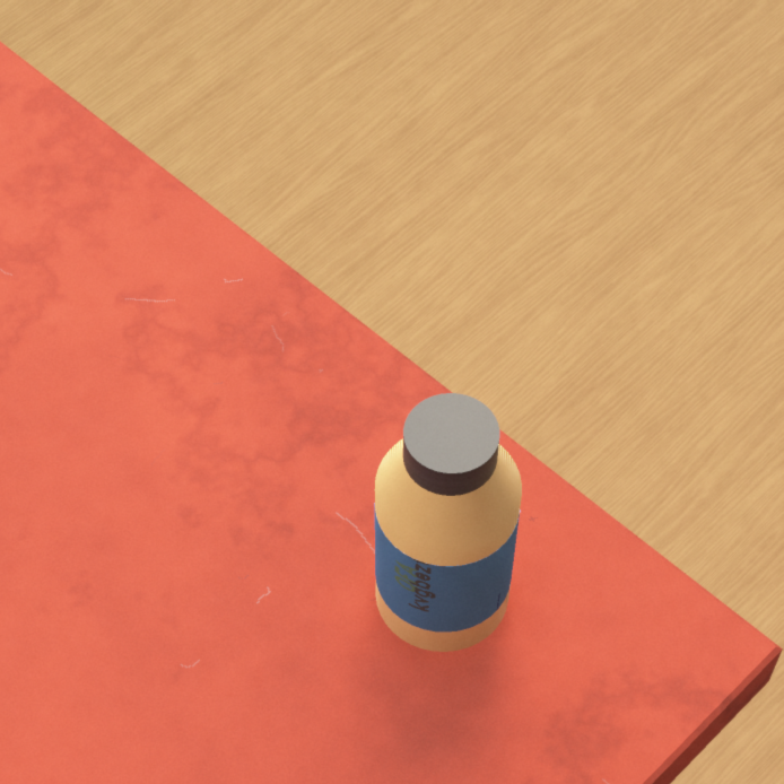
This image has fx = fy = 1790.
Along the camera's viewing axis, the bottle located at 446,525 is 56.7 cm out.
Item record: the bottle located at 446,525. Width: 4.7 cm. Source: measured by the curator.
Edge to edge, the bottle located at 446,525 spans 4.7 cm.
